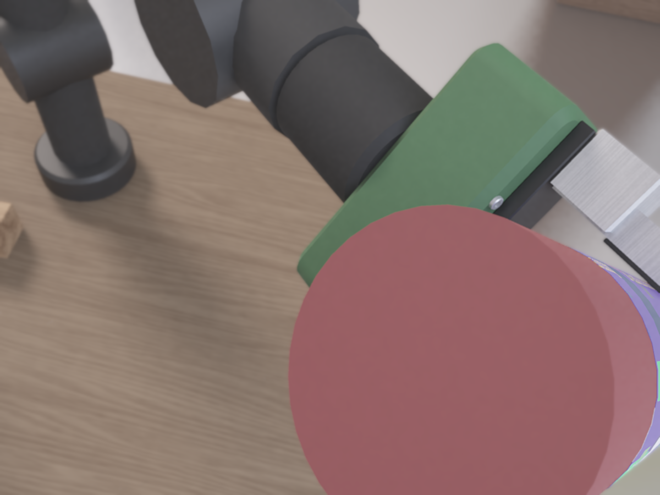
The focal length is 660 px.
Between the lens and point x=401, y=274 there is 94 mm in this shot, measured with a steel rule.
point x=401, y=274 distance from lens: 94 mm
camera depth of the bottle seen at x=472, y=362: 87 mm
